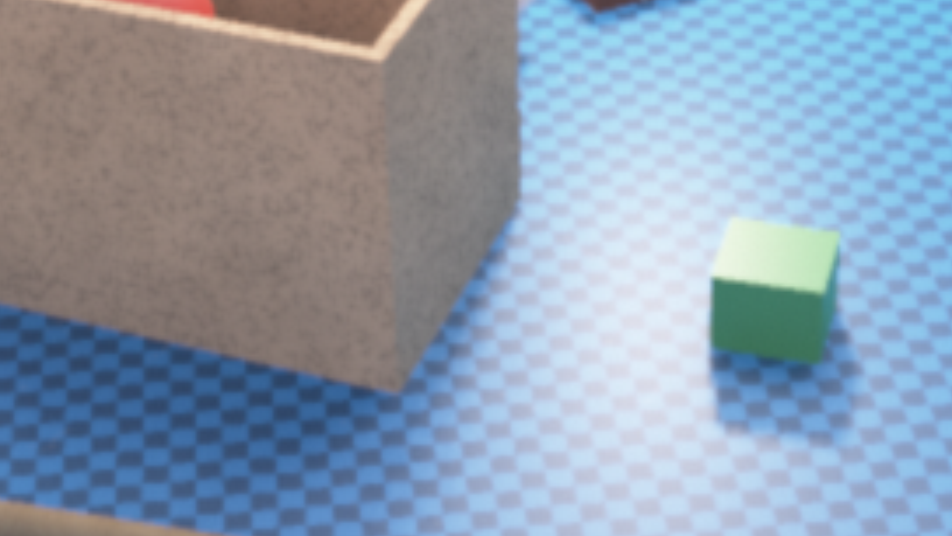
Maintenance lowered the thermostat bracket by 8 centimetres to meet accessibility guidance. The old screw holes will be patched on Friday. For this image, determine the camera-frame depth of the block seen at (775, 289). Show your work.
True size ≈ 6.9 cm
Edges: (710, 281), (835, 299)
Size in the image = √((835 - 710)² + (299 - 281)²) = 126 px
Focal length ≈ 2810 px
Distance from the camera = focal length × true size / size in the image = 2810 × 6.9 / 126 = 153.9 cm
